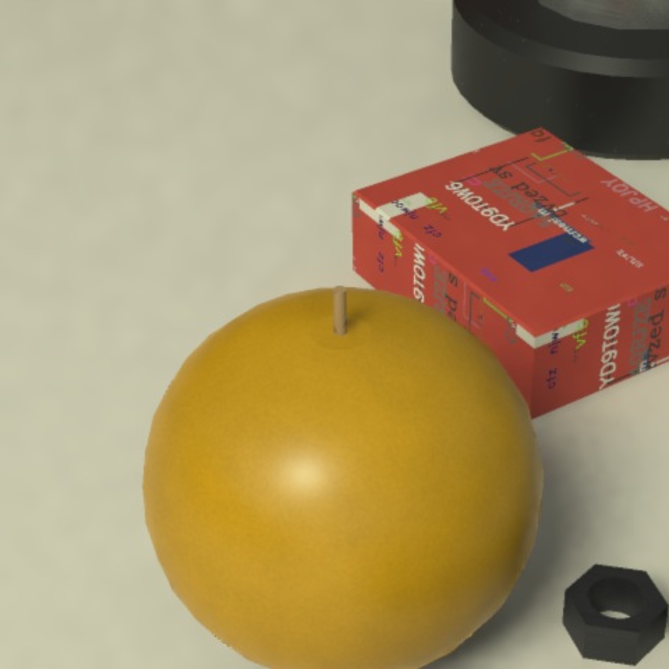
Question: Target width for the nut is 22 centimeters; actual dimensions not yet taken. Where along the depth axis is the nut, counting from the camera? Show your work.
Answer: True size ≈ 2.2 cm
Edge pixels: (564, 607), (666, 622)
Size in pixels = √((666 - 564)² + (622 - 607)²) = 103 px
Focal length ≈ 1740 px
Distance from the camera = focal length · true size / size in pixels = 1740 · 2.2 / 103 = 37.2 cm
